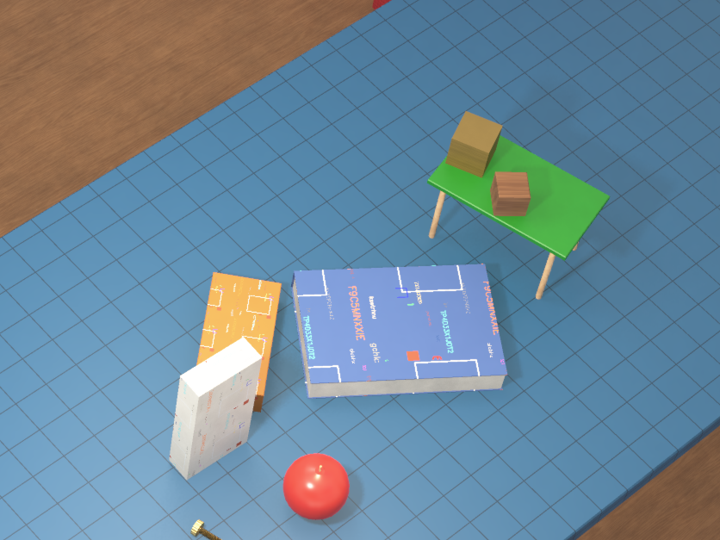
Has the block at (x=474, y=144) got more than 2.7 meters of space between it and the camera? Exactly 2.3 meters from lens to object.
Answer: Nope
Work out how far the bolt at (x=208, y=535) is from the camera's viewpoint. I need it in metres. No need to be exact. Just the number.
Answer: 2.2
